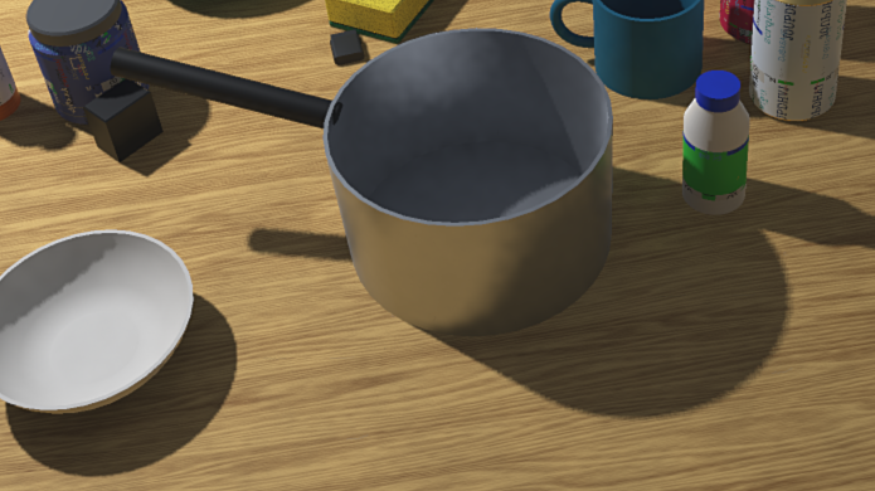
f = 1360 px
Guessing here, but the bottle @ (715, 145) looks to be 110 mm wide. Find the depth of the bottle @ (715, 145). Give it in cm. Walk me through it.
Real size ≈ 4.4 cm
Edge pixels: (684, 141), (748, 144)
Apparent size = √((748 − 684)² + (144 − 141)²) = 64 px
Distance = focal length × real size ÷ apparent size = 1360 × 4.4 ÷ 64 = 93.5 cm
